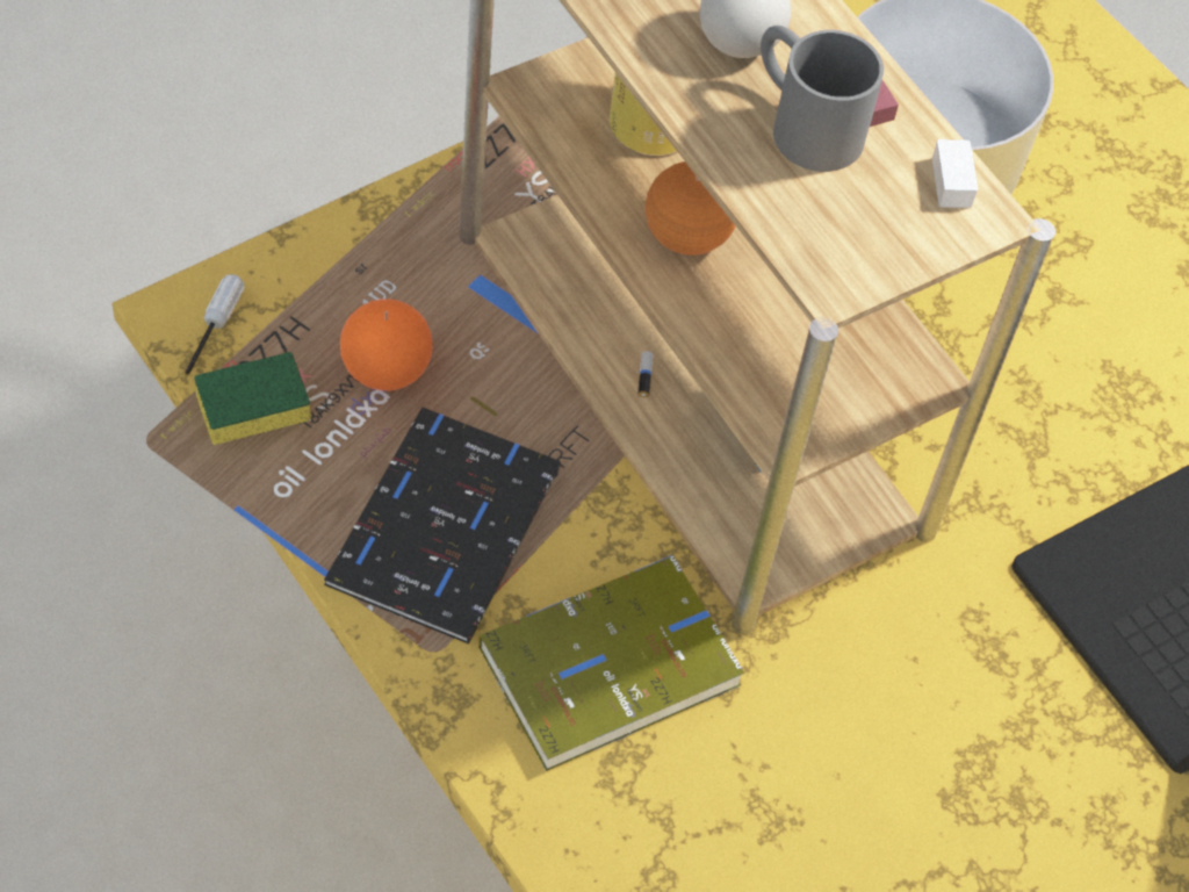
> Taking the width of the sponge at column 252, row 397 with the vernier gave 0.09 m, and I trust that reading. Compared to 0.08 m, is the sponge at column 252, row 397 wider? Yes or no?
yes
